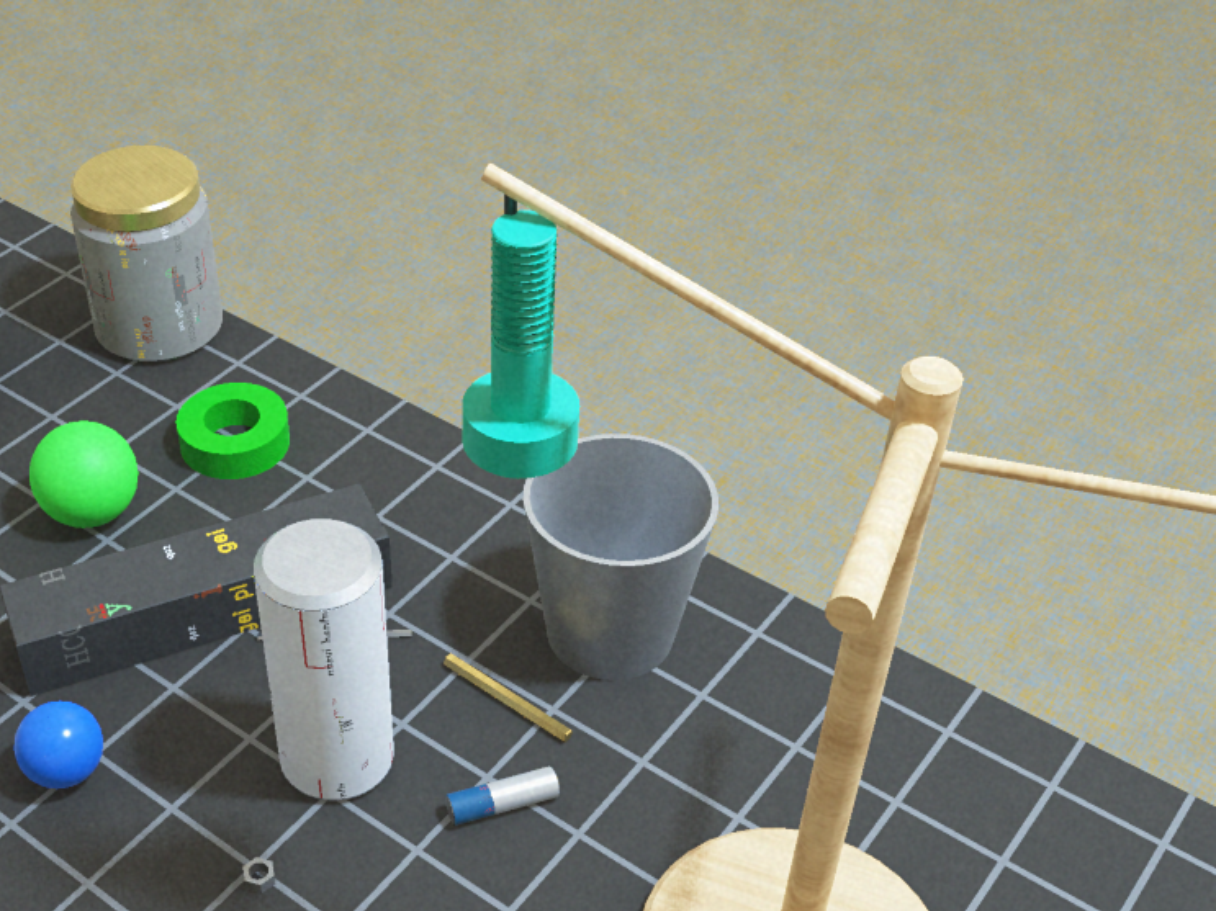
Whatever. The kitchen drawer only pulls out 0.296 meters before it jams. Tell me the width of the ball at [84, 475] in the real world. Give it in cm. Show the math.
Depth ≈ 85.2 cm
Endpoints: (30, 475), (136, 475)
Size in pixels = 136 - 30 = 106 px
Focal length ≈ 1630 px
Physical size = depth · size in pixels / focal length = 85.2 · 106 / 1630 = 5.5 cm
